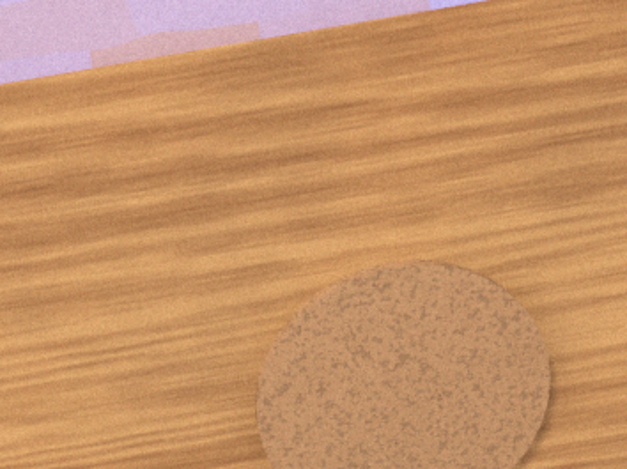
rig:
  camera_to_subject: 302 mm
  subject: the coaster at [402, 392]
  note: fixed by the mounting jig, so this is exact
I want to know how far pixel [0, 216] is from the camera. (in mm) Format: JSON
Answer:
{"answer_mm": 266}
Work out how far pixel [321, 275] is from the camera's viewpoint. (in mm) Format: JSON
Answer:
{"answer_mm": 288}
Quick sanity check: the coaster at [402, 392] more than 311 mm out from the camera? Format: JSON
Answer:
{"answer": false}
